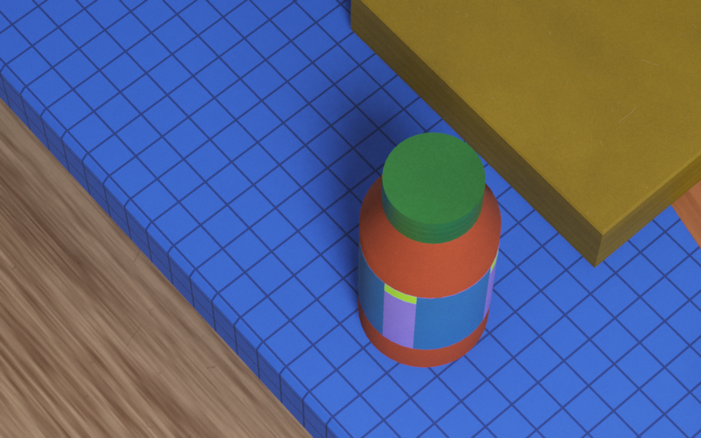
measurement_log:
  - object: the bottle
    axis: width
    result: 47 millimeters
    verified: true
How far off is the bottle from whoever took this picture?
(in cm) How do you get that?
Real size ≈ 4.7 cm (your figure)
Endpoints: (358, 247), (497, 252)
Size in the image = sqrt((497 - 358)^2 + (252 - 247)^2) = 139 px
Focal length ≈ 2170 px
Depth = focal length * real size / size in the image = 2170 * 4.7 / 139 = 73.4 cm
